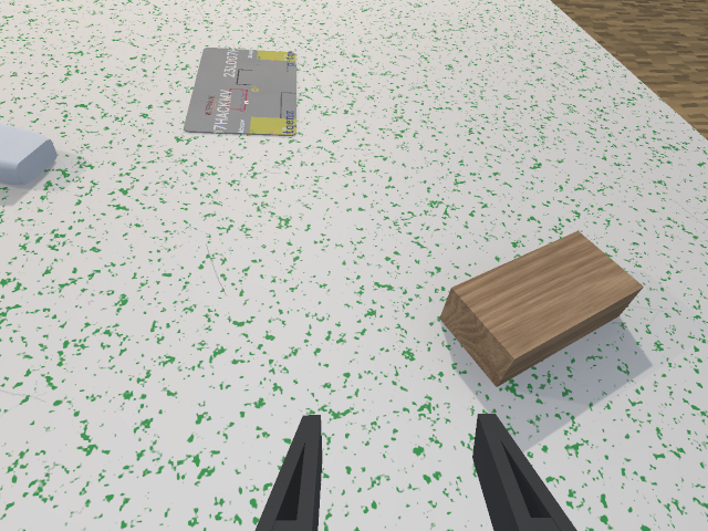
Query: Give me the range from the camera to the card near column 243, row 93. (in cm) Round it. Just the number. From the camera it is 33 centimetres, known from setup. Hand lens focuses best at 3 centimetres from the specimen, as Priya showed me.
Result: 33
